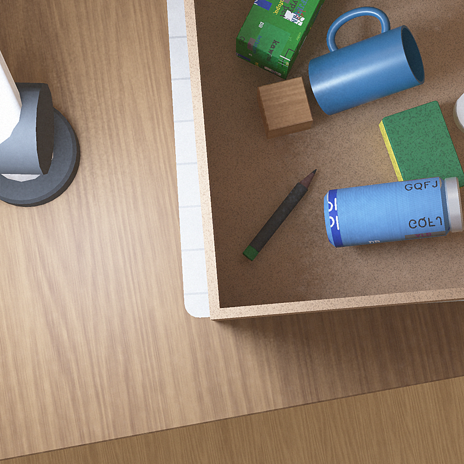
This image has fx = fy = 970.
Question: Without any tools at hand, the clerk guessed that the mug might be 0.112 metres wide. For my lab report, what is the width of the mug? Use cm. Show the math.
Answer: Distance ≈ 109.0 cm
Edges: (308, 73), (413, 37)
Span in pixels = √((413 − 308)² + (73 − 37)²) = 111 px
Actual span = distance × span in pixels ÷ focal length = 109.0 × 111 ÷ 970 = 12.5 cm
